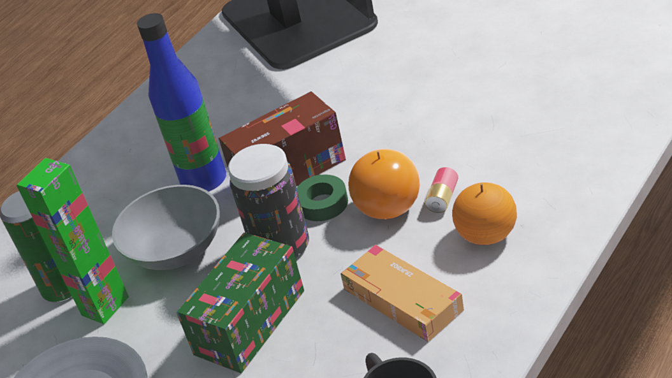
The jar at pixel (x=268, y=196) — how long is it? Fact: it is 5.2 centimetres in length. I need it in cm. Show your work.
Physical size = 5.2 cm (as stated)
There's nothing to calculate: the length is 5.2 cm.
